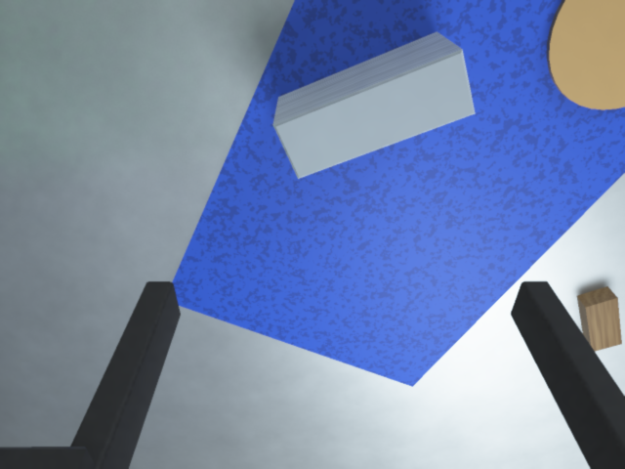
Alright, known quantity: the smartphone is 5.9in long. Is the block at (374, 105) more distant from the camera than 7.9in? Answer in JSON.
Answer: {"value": true}
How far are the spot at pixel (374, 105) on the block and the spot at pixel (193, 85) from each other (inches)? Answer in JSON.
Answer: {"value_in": 4.9}
